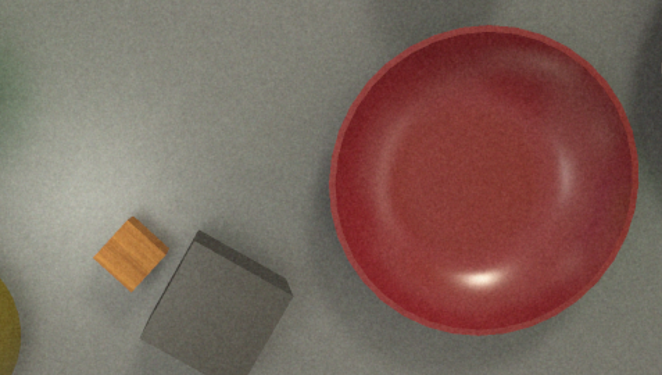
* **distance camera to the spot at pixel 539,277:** 17.5 inches
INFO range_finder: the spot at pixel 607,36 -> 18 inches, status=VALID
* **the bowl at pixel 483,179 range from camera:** 17.7 inches
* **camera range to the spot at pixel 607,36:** 18 inches
